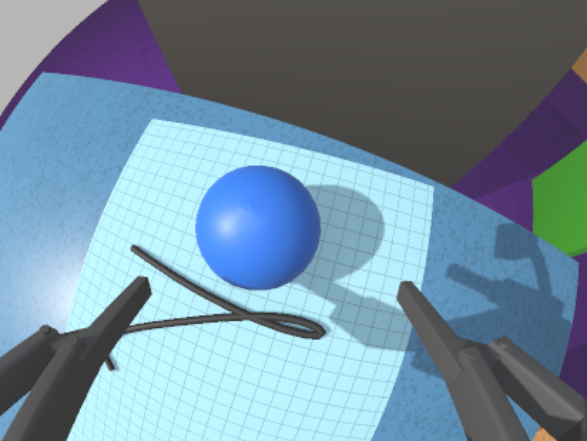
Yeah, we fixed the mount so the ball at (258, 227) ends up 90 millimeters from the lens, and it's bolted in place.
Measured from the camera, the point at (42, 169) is 169 millimeters away.
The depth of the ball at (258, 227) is 90 millimeters.
